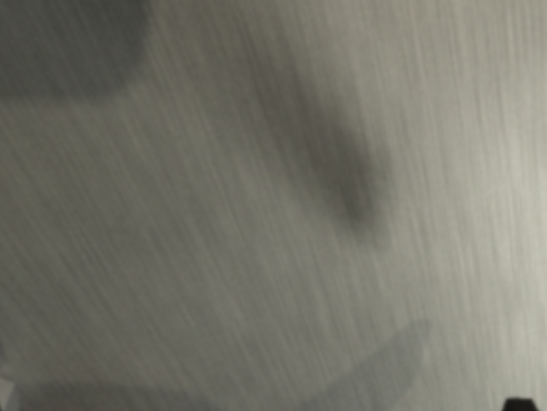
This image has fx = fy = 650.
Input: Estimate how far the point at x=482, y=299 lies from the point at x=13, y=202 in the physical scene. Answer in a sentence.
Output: The straight-line distance between the point at x=13, y=202 and the point at x=482, y=299 is 9.8 cm.
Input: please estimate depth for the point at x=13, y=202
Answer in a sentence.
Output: In camera coordinates, the point at x=13, y=202 has a depth of 12.5 cm.
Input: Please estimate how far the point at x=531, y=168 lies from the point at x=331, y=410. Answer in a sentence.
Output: Measured point to point, the point at x=531, y=168 and the point at x=331, y=410 are 7.8 cm apart.
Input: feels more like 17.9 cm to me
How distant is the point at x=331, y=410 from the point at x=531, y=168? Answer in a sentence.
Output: The Euclidean distance from the point at x=531, y=168 to the point at x=331, y=410 measures 7.8 cm.
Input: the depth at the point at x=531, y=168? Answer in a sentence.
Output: Seen from the camera, the point at x=531, y=168 lies at a depth of 12 cm.
